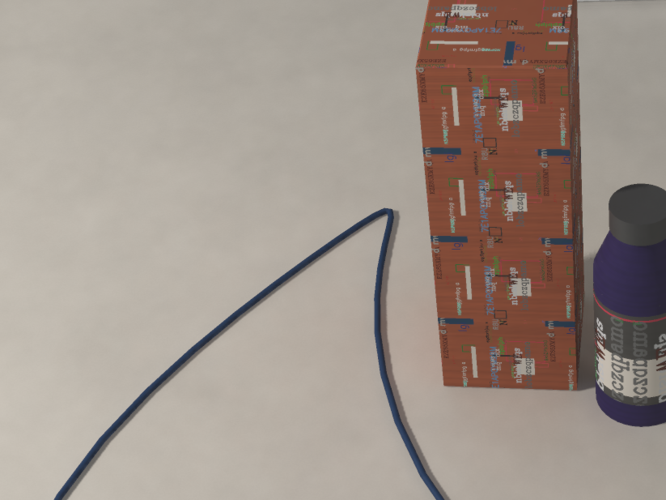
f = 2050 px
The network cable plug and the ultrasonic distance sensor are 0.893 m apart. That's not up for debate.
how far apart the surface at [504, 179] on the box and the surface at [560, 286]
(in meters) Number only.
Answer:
0.071
